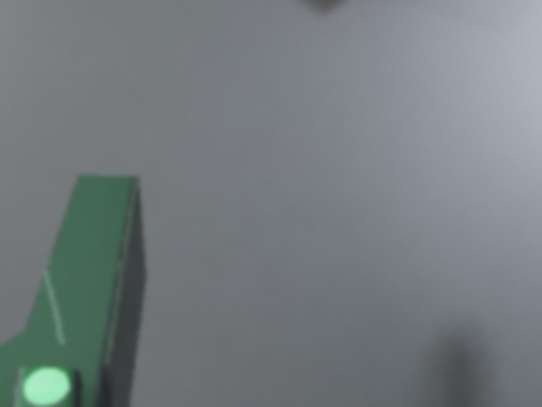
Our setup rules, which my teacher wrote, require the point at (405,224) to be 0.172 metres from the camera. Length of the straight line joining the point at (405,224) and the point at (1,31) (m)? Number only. 0.116
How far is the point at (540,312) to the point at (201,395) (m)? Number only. 0.083
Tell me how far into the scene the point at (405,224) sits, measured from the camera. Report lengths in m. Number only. 0.239
